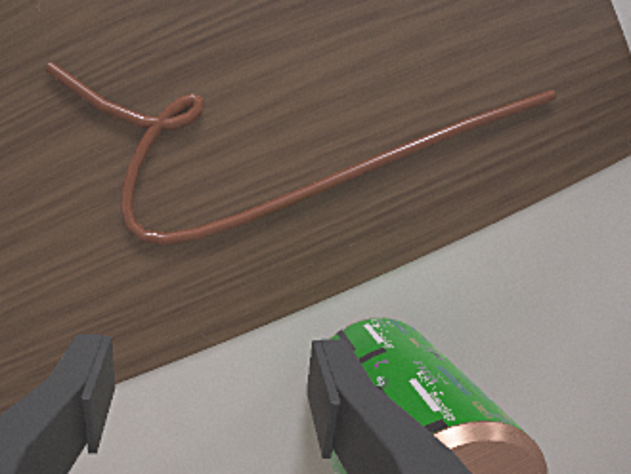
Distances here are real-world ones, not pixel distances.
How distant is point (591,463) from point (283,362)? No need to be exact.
8 inches
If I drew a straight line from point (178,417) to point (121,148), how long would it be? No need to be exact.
5 inches
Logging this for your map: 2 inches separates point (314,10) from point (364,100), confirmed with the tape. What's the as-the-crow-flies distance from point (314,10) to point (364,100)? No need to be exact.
2 inches
